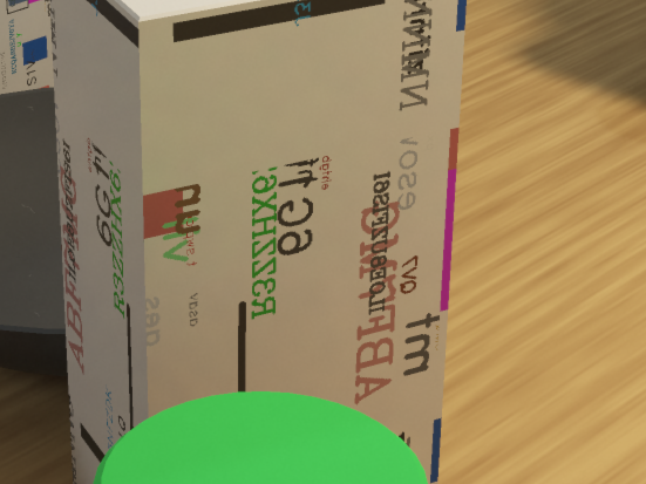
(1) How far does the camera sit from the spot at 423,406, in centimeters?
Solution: 57.8
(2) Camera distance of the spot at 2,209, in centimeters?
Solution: 74.2
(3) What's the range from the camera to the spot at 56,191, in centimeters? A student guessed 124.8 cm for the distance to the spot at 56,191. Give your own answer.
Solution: 75.2
